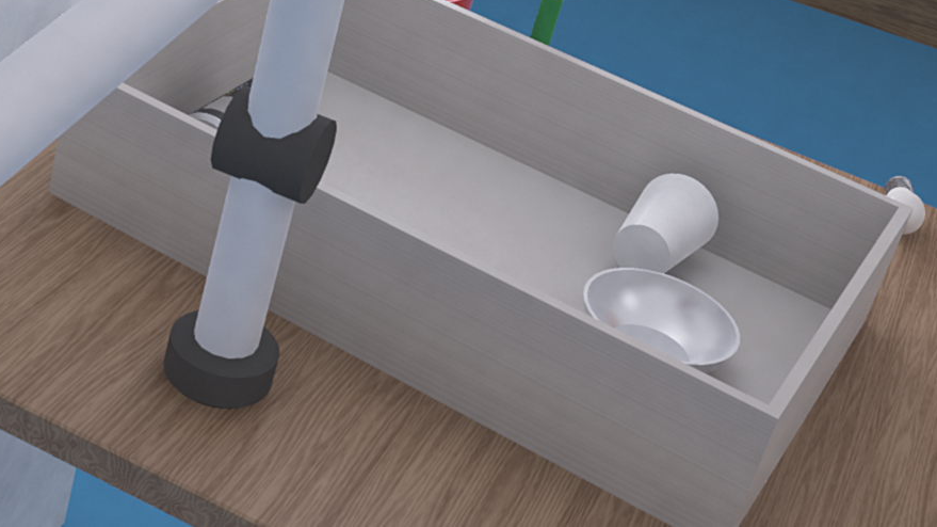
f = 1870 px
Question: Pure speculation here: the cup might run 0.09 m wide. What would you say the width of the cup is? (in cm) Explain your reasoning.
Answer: Distance from the camera ≈ 160.8 cm
Opposite edges: (632, 208), (698, 248)
Span in the image = √((698 - 632)² + (248 - 208)²) = 77 px
Real span = distance from the camera · span in the image / focal length = 160.8 · 77 / 1870 = 6.6 cm
